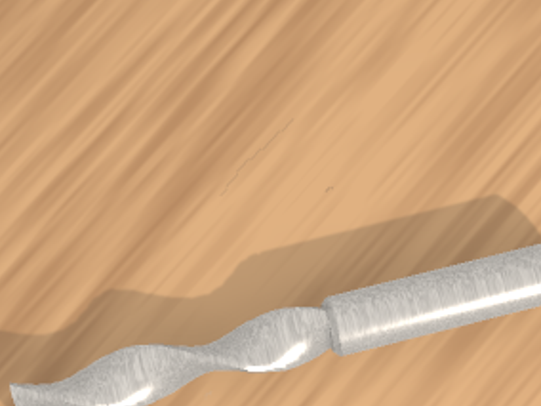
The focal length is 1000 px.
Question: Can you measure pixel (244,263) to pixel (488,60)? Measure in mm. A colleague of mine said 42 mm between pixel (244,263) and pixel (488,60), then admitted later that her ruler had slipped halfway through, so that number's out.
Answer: 70

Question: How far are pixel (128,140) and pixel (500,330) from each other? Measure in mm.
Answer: 89

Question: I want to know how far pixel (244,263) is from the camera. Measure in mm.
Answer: 212

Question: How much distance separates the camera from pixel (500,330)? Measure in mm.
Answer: 213

